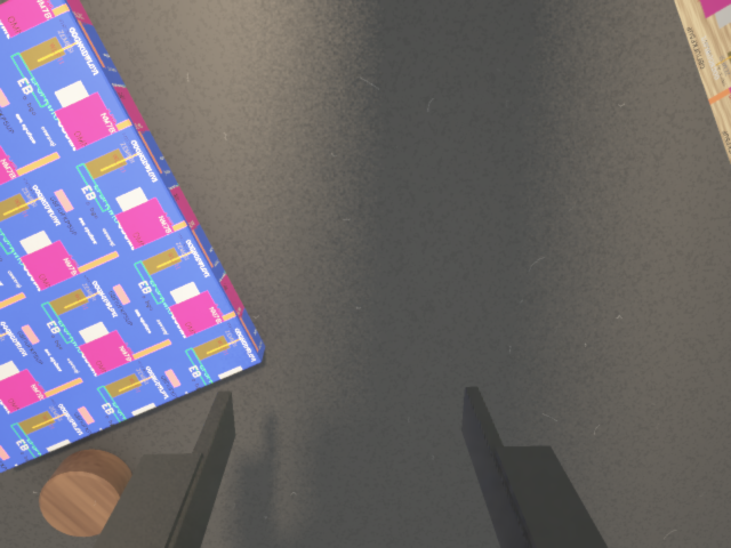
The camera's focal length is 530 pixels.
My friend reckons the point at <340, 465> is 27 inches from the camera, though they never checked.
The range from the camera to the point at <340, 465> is 13 inches.
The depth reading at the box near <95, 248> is 10 inches.
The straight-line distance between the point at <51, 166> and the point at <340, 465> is 9 inches.
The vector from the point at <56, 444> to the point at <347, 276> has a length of 7 inches.
